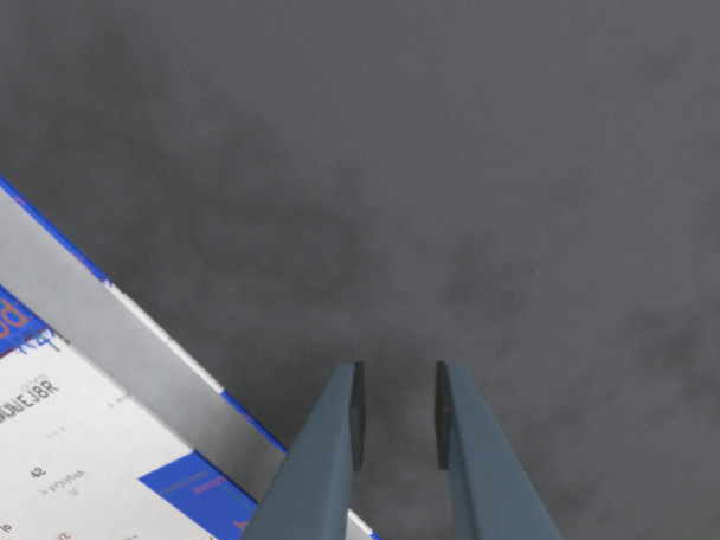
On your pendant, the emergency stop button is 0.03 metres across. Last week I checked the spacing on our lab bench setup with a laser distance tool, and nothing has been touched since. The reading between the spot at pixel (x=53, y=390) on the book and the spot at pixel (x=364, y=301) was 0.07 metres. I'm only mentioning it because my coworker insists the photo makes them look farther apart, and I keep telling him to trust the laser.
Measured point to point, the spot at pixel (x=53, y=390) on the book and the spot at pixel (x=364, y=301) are 0.07 metres apart.
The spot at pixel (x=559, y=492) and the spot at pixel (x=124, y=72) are 0.16 metres apart.
